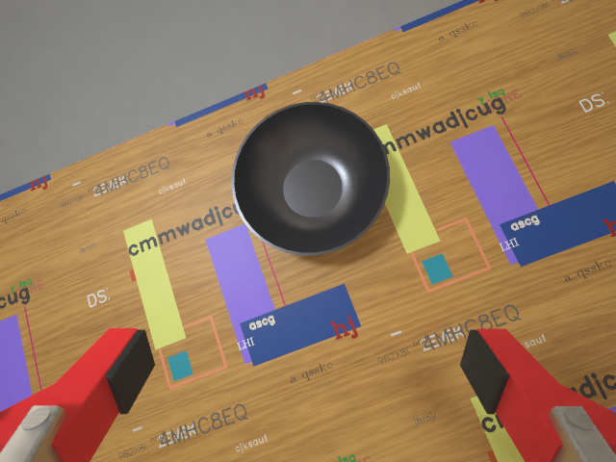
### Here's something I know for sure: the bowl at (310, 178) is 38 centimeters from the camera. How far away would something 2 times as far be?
76 centimeters.

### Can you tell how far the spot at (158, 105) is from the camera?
114.2 centimeters.

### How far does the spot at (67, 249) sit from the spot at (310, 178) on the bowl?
33.8 centimeters.

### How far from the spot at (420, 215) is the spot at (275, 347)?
23.4 centimeters.

